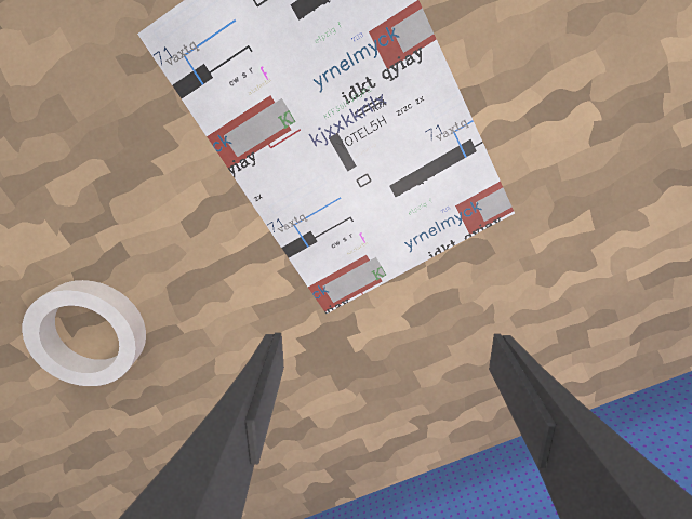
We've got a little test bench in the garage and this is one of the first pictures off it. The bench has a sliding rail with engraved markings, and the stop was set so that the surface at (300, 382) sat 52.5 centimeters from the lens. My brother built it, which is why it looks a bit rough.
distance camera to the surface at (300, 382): 52.5 centimeters.
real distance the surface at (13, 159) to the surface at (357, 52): 36.5 centimeters.
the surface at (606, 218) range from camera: 45.9 centimeters.
